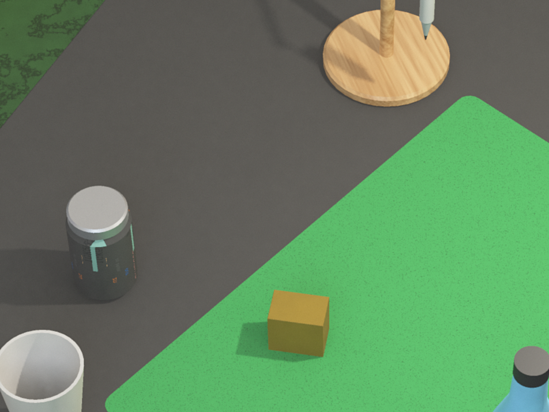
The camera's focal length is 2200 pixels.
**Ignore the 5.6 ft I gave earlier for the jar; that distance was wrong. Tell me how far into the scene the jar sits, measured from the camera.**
~6.7 ft.

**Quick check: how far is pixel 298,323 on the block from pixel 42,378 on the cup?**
~0.8 ft.

